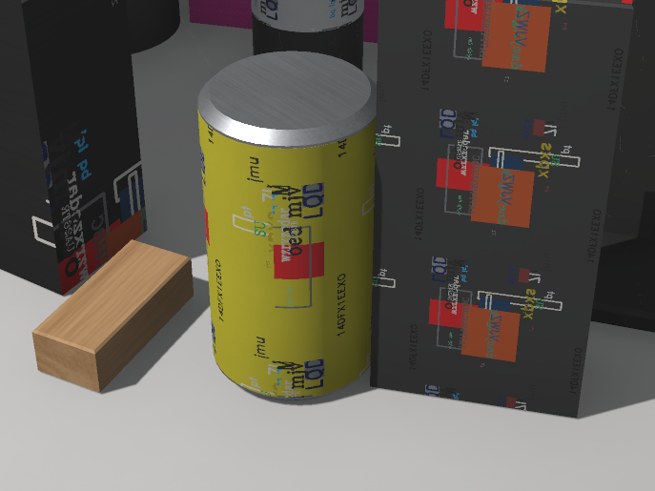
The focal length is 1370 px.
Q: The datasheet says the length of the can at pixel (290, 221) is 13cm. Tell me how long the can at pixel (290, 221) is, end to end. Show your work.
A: True size = 13.0 cm (as stated)
Answer: 13.0 cm
